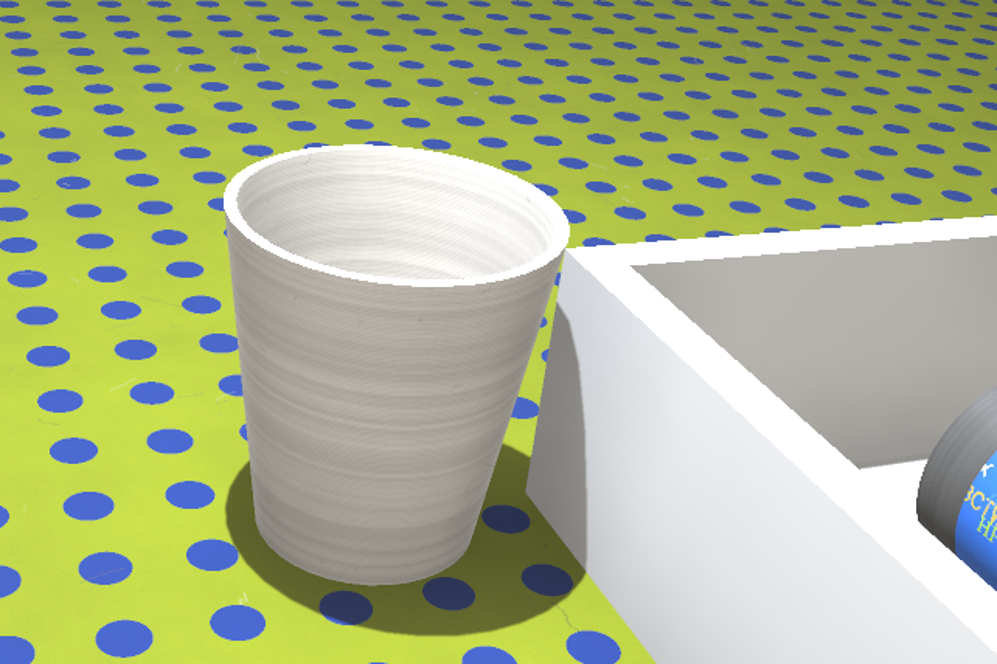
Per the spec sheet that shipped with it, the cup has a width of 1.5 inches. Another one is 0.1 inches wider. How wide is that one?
Going by the figure you gave, it's 1.6 inches.
